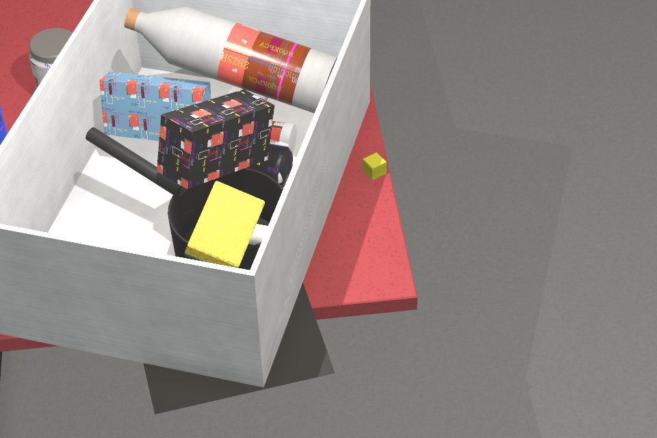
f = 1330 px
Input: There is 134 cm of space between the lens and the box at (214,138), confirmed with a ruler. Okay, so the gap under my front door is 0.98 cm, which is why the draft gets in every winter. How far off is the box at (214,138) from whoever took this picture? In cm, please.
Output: 134
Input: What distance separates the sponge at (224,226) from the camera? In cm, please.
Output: 130
